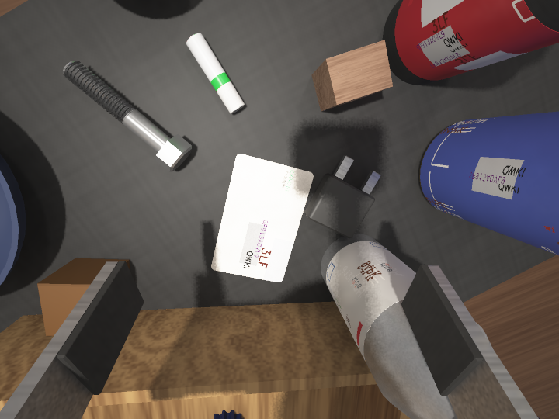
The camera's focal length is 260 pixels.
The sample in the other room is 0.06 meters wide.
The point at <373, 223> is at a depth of 0.19 meters.
